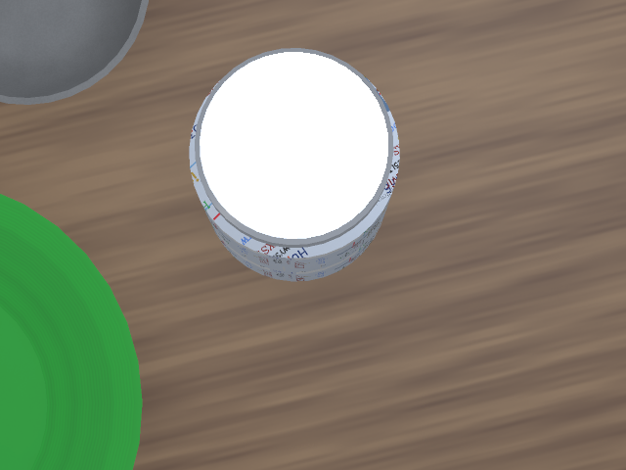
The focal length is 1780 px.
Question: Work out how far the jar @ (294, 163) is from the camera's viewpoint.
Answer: About 0.656 meters.

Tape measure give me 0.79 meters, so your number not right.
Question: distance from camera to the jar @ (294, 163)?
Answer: 0.79 meters.

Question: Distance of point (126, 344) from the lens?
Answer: About 0.918 meters.

